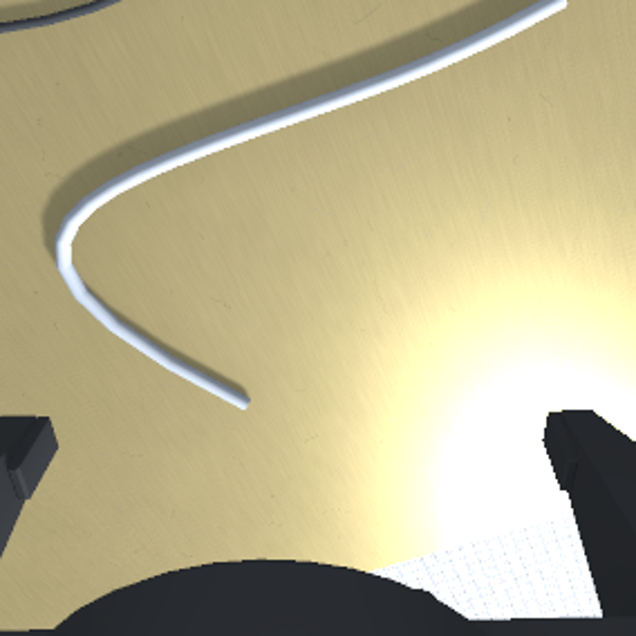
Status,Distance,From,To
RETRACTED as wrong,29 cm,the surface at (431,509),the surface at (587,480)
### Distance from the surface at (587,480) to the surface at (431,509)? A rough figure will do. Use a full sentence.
The direct distance between the surface at (431,509) and the surface at (587,480) works out to 24 cm.

